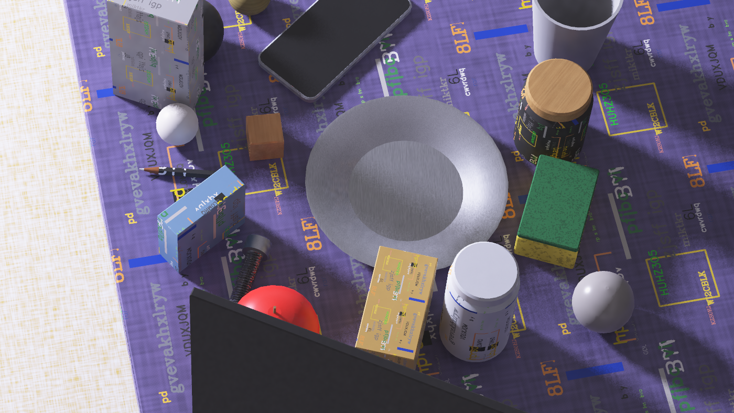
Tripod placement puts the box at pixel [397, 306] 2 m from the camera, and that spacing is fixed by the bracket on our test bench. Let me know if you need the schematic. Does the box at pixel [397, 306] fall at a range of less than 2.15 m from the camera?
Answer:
Yes.
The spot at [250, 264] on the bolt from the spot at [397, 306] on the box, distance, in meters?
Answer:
0.14 m.
